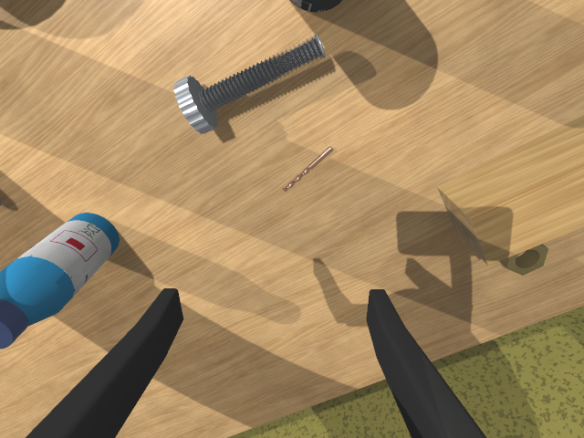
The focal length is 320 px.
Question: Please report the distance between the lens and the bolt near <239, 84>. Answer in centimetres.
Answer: 21.7cm

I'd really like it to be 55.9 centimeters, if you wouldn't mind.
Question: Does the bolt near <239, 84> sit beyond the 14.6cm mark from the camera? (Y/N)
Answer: Y

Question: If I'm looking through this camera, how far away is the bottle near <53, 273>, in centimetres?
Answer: 22.7cm

